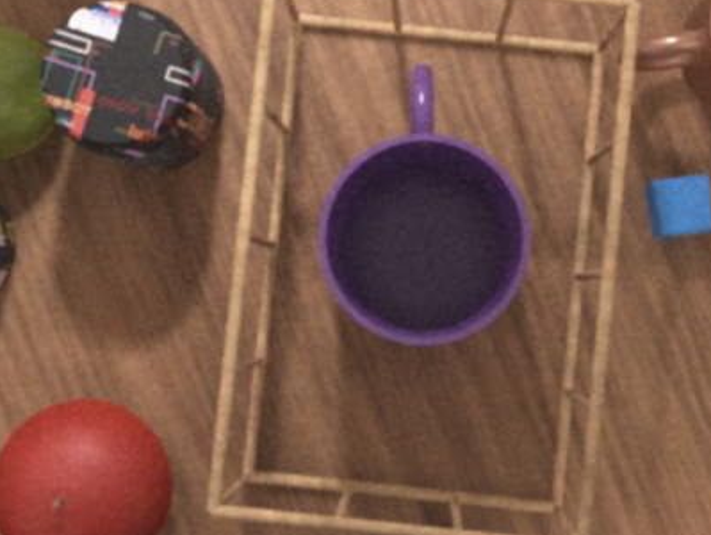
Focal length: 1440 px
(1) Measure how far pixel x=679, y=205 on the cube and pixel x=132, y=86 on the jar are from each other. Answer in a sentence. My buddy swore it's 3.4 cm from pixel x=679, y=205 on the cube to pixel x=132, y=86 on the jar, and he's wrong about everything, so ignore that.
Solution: I get 25.6 cm.
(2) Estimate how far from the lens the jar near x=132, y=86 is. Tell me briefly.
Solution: Looks like 60.7 cm.
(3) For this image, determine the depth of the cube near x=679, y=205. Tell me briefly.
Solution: Close to 66.6 cm.
